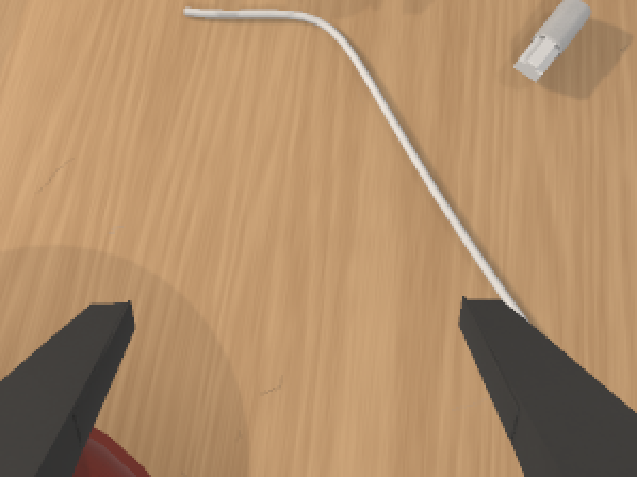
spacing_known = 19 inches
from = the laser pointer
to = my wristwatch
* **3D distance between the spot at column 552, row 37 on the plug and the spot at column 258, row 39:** 4.9 inches
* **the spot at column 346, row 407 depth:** 7.7 inches
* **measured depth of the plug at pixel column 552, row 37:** 8.5 inches
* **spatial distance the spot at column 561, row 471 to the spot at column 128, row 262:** 6.7 inches
